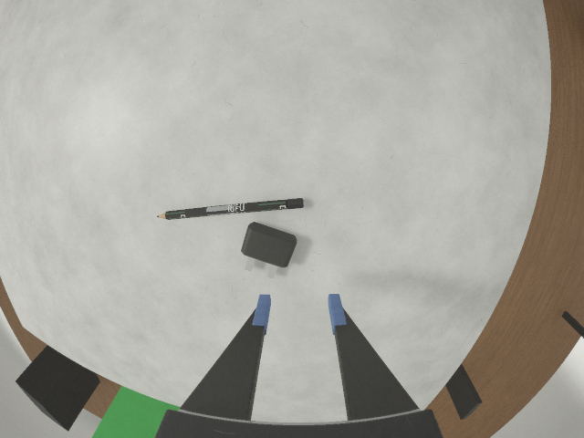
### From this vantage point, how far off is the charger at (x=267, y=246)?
Roughly 0.213 metres

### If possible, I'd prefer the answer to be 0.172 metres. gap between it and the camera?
Roughly 0.213 metres

